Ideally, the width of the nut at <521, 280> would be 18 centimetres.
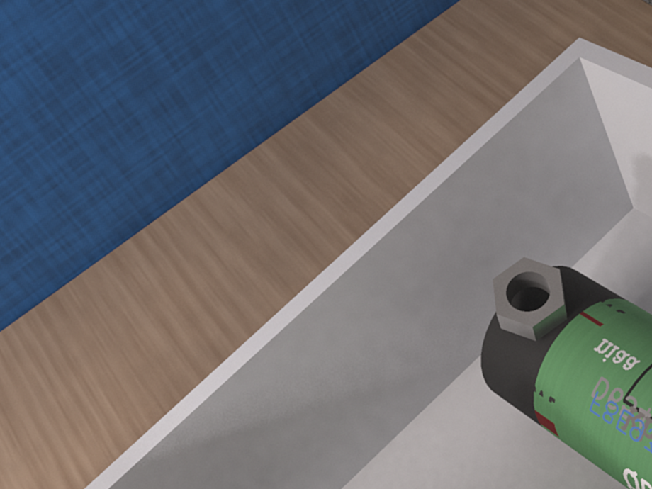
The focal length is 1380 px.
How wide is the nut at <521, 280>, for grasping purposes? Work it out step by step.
Depth ≈ 65.1 cm
Endpoints: (495, 303), (563, 294)
Size in pixels = sqrt((563 - 495)^2 + (303 - 294)^2) = 69 px
Real size = depth * size in pixels / focal length = 65.1 * 69 / 1380 = 3.3 cm
